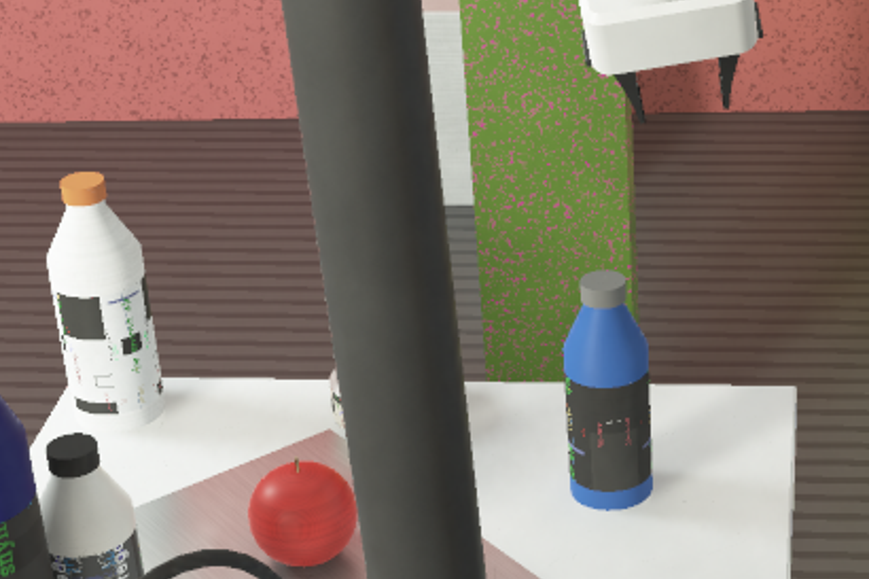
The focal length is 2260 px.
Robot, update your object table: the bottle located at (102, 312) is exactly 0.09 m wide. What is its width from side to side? 0.09 m
